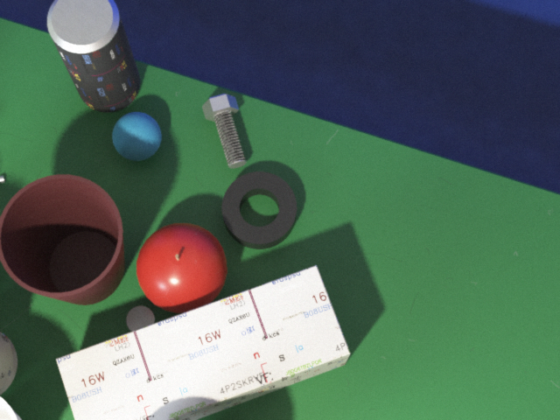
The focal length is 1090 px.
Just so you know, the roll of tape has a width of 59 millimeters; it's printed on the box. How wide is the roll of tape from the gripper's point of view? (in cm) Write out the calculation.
Real size ≈ 5.9 cm (as stated)
Answer: 5.9 cm
